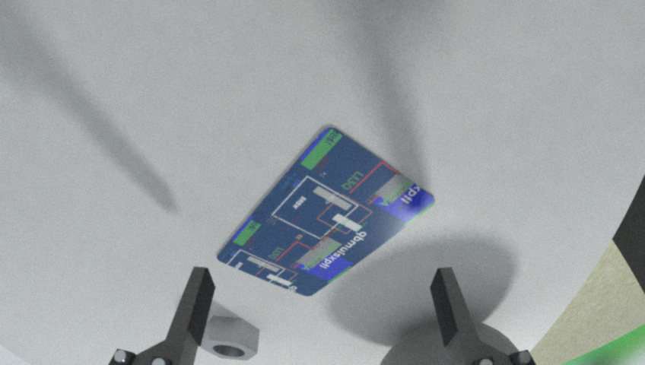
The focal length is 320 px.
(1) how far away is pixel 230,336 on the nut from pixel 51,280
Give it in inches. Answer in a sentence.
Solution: Pixel 230,336 on the nut and pixel 51,280 are 5.7 inches apart.
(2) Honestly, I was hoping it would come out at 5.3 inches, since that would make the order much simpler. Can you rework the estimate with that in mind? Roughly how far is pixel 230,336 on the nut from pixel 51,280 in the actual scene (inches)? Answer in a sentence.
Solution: The distance from pixel 230,336 on the nut to pixel 51,280 is 5.7 inches.
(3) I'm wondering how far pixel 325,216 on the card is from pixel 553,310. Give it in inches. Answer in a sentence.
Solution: The direct distance between pixel 325,216 on the card and pixel 553,310 works out to 8.8 inches.
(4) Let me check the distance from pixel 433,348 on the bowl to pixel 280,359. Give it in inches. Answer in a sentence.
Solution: Measured point to point, pixel 433,348 on the bowl and pixel 280,359 are 5.1 inches apart.
